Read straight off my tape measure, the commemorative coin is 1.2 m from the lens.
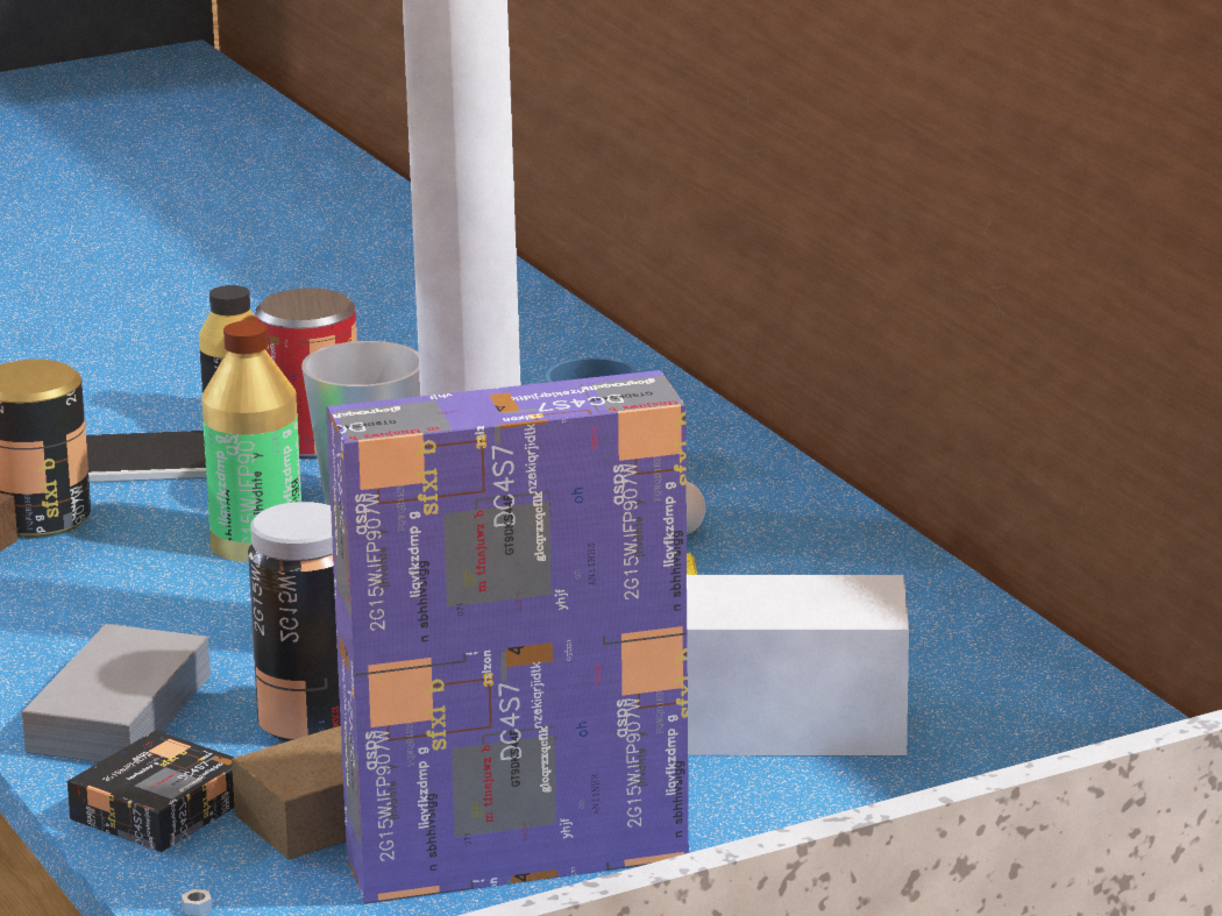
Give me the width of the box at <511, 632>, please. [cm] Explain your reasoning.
Depth ≈ 224.8 cm
Edge pixels: (338, 645), (685, 629)
Apparent size = √((685 - 338)² + (645 - 629)²) = 347 px
Focal length ≈ 3900 px
True size = depth · apparent size / focal length = 224.8 · 347 / 3900 = 20.0 cm
